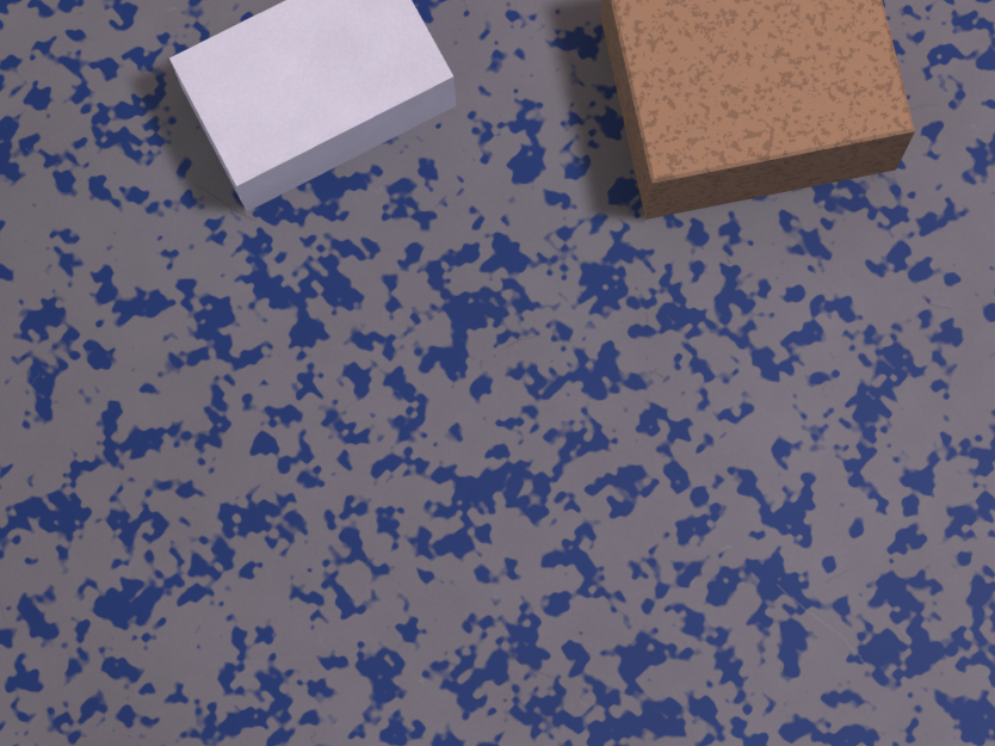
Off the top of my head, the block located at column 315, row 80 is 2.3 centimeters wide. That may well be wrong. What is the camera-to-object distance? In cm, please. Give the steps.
Actual size ≈ 4.3 cm
Endpoints: (278, 4), (355, 156)
Apparent size = √((355 − 278)² + (156 − 4)²) = 170 px
Focal length ≈ 2590 px
Depth = focal length × actual size ÷ apparent size = 2590 × 4.3 ÷ 170 = 65.5 cm
